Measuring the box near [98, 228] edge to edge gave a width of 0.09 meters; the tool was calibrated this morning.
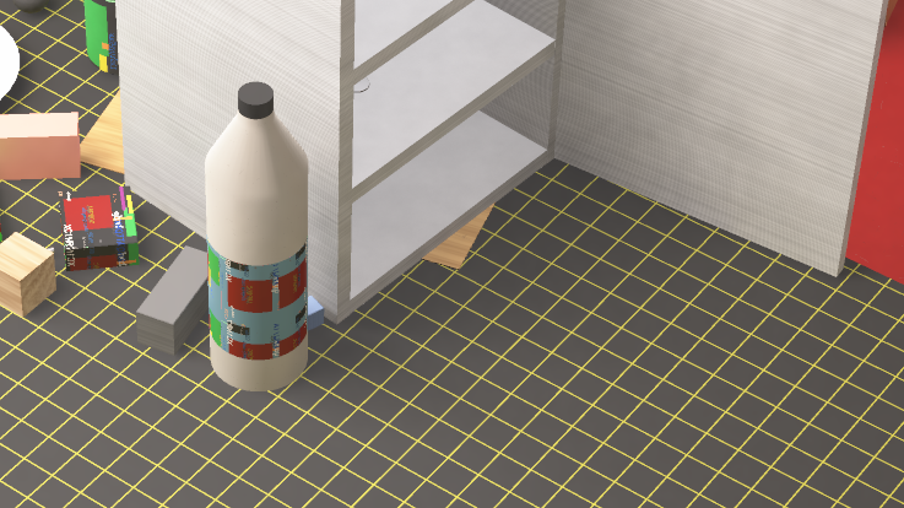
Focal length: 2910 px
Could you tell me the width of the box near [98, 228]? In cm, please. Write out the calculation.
True size ≈ 9.0 cm (your figure)
So the width is 9.0 cm.
